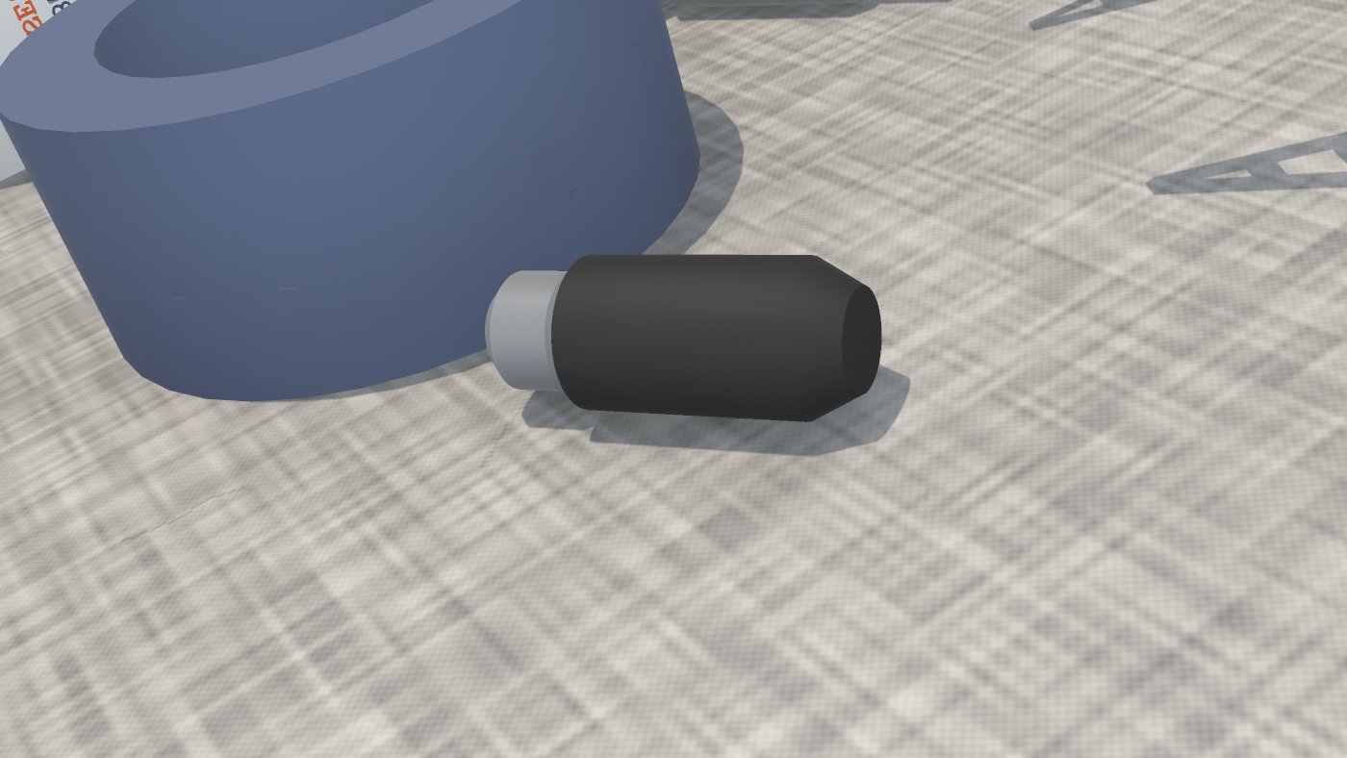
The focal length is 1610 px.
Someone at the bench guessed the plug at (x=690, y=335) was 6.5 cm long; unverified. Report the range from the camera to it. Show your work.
Physical size: about 5.4 cm
Edge pixels: (485, 336), (880, 339)
Apparent size = sqrt((880 - 485)^2 + (339 - 336)^2) = 395 px
Depth = focal length * physical size / apparent size = 1610 * 5.4 / 395 = 22.0 cm
